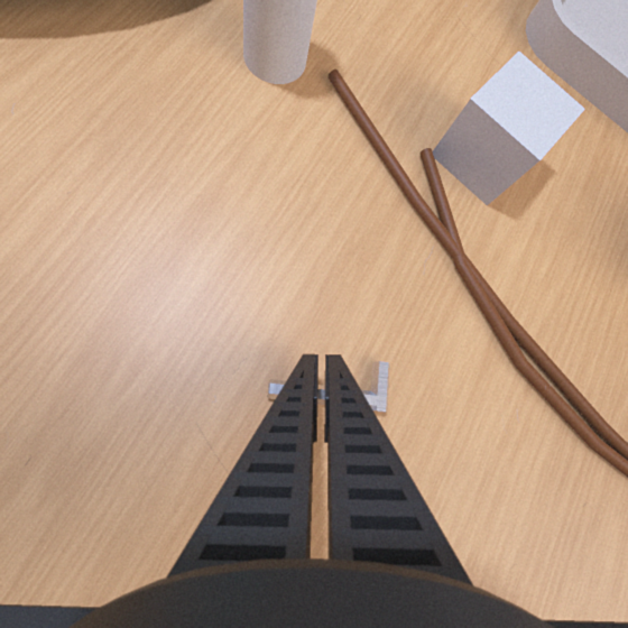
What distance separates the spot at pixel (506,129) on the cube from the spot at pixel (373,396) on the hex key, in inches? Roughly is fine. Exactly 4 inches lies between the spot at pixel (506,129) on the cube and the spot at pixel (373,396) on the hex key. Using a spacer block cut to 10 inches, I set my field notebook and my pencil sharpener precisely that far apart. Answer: 4
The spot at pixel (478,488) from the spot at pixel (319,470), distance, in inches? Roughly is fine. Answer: 2
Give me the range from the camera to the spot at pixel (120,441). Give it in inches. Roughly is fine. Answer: 5
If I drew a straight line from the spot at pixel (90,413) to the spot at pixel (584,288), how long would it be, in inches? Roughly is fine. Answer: 7
